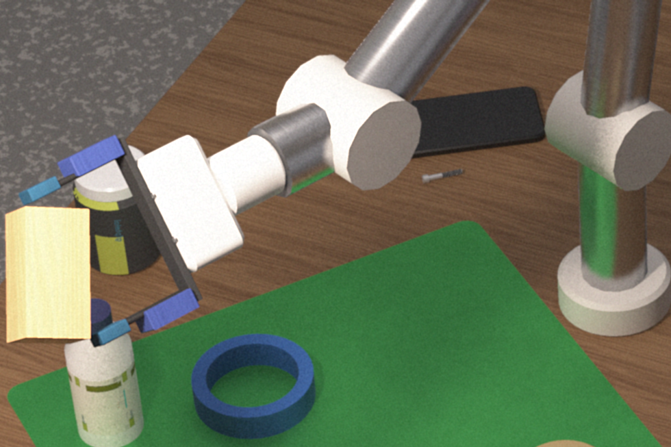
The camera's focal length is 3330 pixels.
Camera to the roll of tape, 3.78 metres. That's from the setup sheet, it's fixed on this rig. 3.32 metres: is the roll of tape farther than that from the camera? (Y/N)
Y
